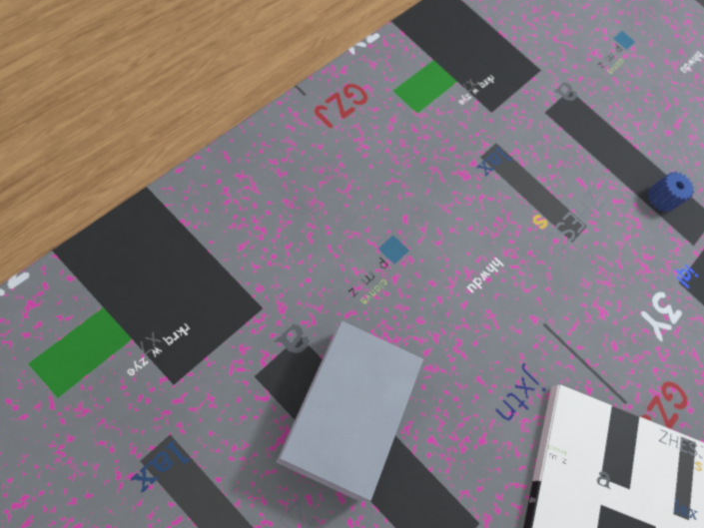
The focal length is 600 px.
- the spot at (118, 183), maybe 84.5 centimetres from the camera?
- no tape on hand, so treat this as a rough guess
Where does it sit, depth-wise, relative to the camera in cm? 105.2
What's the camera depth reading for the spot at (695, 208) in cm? 47.6
